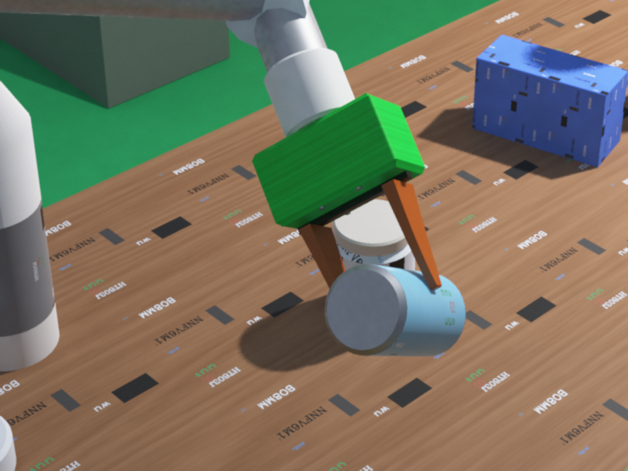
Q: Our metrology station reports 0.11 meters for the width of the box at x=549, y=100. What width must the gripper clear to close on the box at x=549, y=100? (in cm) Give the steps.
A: Actual span ≈ 11.0 cm, as given
There's nothing to calculate: the width is 11.0 cm.
